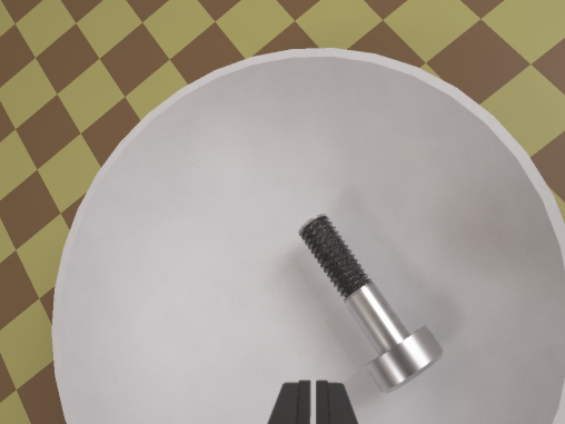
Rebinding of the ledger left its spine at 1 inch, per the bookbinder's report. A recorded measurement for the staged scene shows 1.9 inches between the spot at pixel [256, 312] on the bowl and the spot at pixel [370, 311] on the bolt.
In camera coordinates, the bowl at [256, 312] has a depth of 6.6 inches.
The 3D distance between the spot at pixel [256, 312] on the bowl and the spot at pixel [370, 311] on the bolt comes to 1.9 inches.
